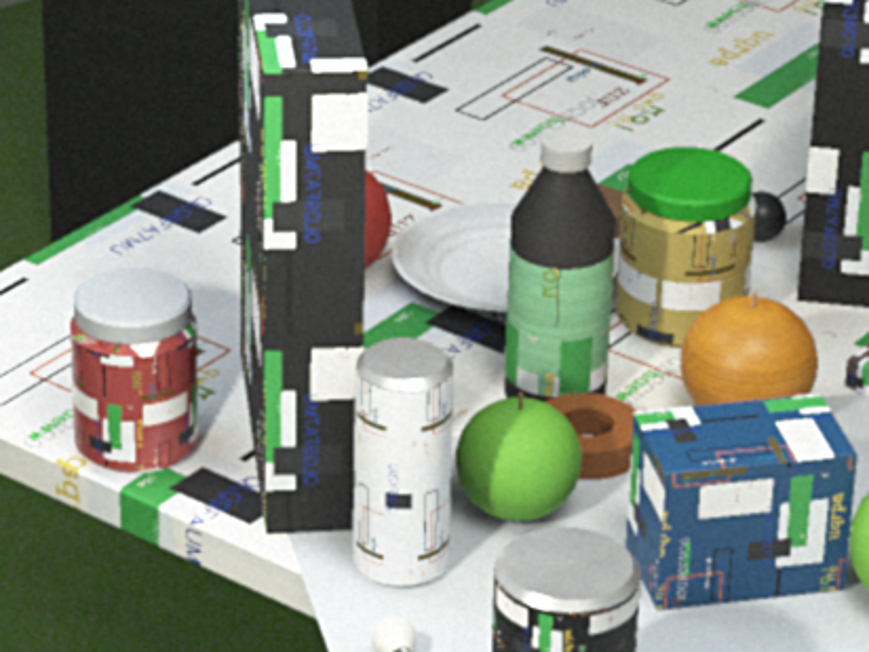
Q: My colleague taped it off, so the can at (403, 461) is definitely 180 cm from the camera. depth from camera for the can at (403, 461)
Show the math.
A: Distance from the camera ≈ 180.0 cm (as stated)
No estimate is needed, so the answer is 180.0 cm.
